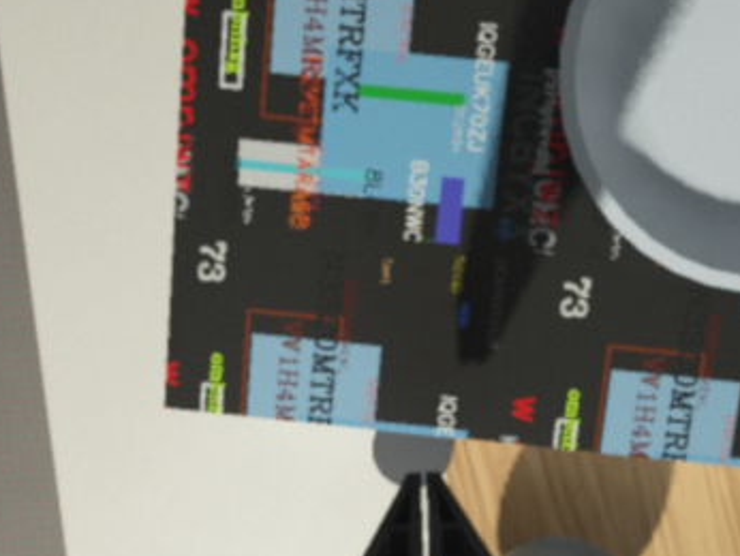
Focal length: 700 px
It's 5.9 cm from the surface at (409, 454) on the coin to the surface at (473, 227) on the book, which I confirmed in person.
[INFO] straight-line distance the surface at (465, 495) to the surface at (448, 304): 5.5 cm
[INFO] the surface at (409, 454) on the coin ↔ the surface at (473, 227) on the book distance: 5.9 cm
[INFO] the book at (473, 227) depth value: 12.9 cm
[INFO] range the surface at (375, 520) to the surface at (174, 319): 6.8 cm
